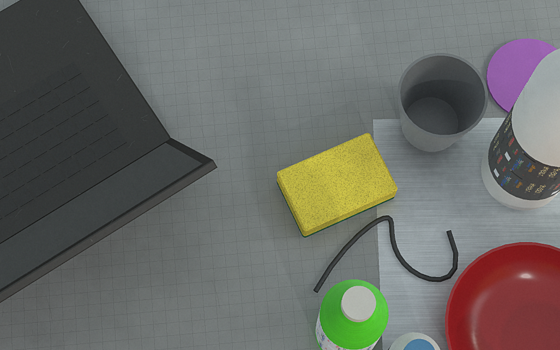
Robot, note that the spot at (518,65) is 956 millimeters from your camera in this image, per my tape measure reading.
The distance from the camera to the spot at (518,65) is 956 millimeters.
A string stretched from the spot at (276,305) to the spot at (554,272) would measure 230 millimeters.
